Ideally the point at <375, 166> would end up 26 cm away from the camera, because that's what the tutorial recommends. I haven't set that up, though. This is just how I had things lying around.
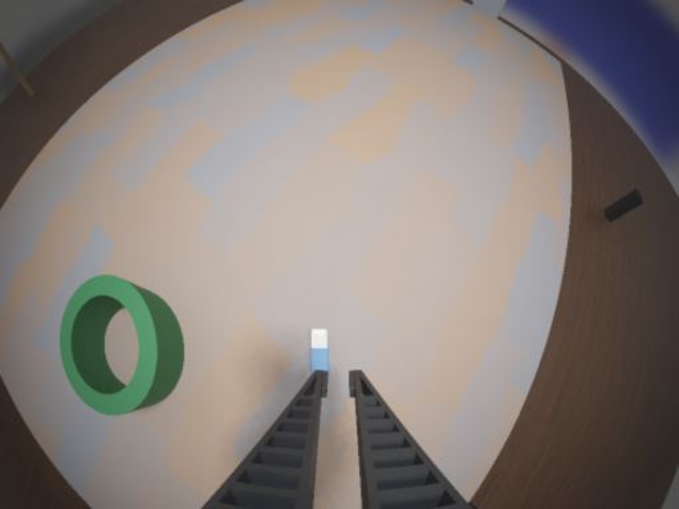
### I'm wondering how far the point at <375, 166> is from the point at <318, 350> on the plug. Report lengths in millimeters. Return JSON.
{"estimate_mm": 189}

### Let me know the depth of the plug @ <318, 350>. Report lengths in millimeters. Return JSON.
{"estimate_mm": 200}

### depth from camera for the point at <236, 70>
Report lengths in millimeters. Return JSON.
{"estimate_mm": 310}

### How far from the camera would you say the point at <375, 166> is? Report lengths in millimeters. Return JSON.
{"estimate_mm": 276}

